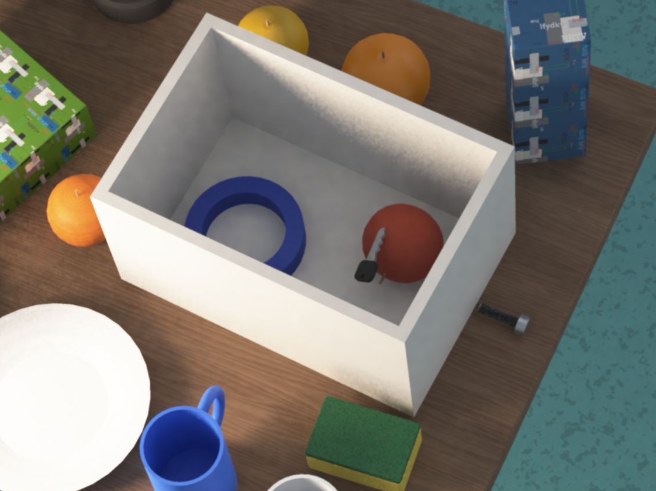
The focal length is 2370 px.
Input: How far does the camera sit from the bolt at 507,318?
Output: 210 cm
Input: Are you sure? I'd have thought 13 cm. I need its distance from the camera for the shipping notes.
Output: 210 cm
